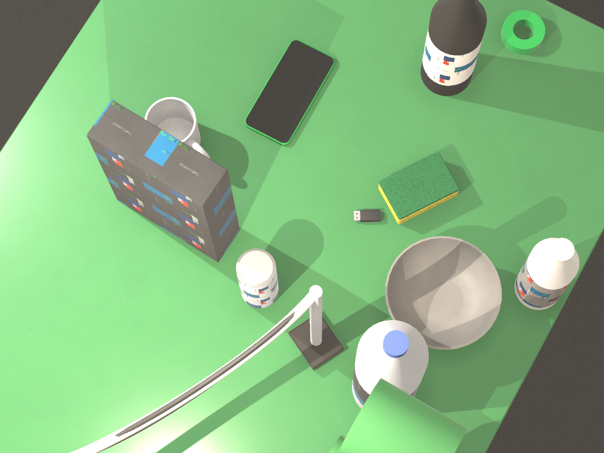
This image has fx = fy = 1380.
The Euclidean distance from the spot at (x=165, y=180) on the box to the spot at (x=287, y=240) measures 0.31 meters.
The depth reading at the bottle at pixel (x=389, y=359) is 1.62 meters.
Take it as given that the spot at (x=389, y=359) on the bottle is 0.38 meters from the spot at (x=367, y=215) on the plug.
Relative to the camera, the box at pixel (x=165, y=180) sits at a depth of 1.7 meters.
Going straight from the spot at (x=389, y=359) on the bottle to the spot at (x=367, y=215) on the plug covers 0.38 meters.
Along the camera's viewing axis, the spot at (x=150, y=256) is 1.96 meters out.
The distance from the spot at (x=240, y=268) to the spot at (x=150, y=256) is 0.2 meters.
